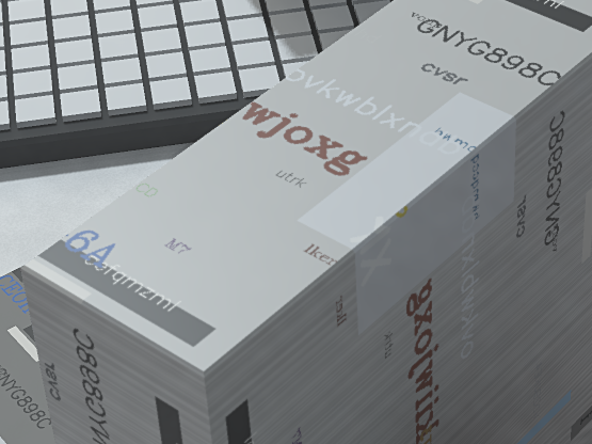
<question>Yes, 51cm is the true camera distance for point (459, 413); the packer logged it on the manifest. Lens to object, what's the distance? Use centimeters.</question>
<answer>51 cm</answer>
